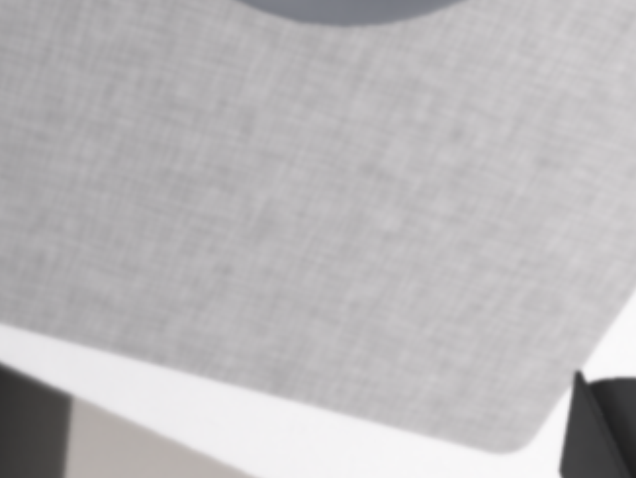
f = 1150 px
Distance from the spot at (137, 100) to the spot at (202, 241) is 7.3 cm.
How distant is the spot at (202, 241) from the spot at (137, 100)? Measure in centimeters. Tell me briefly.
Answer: The spot at (137, 100) and the spot at (202, 241) are 7.3 cm apart.
